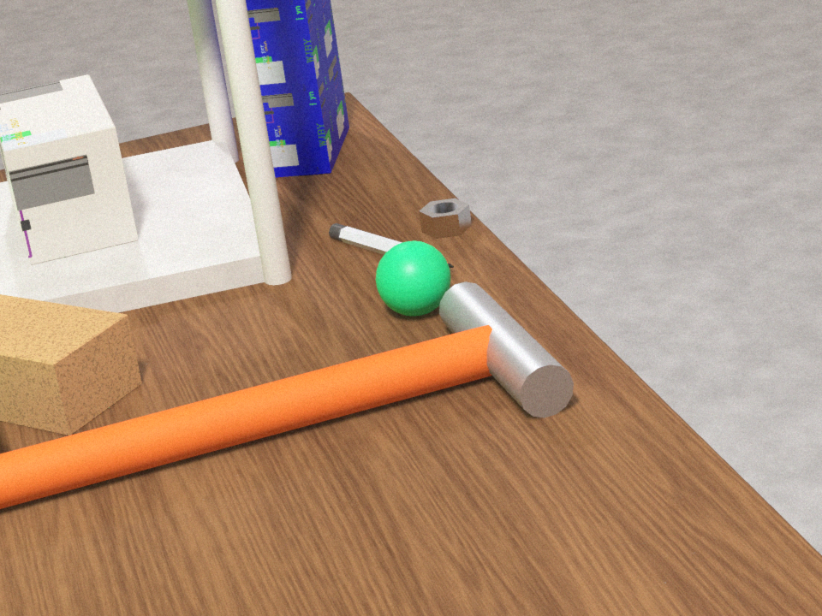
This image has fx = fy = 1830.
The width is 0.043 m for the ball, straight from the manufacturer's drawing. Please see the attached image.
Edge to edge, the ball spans 0.043 m.
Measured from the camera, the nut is 1.171 m away.
